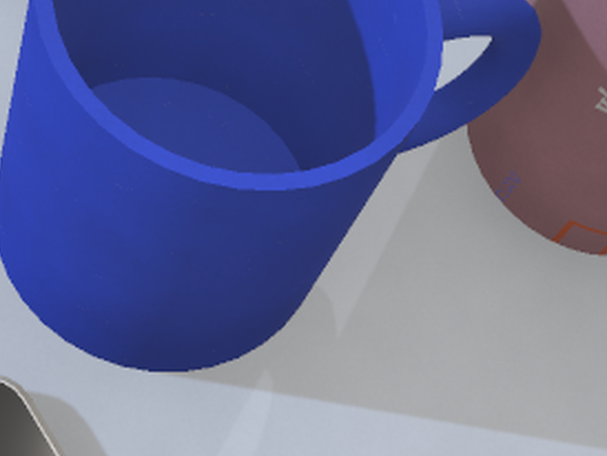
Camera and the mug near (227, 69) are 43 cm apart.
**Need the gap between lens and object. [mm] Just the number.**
430

